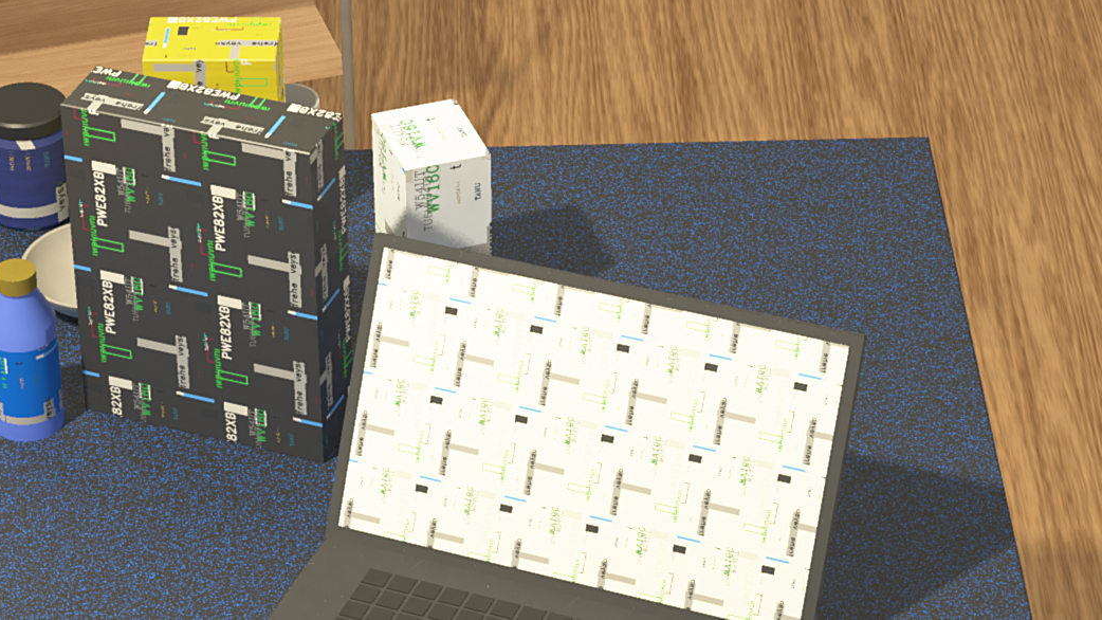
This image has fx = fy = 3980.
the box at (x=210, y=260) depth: 2.8 m
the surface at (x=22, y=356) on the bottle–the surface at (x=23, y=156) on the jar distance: 0.3 m
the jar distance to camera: 3.1 m
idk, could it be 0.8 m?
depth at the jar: 3.1 m
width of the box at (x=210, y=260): 0.2 m
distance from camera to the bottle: 2.9 m
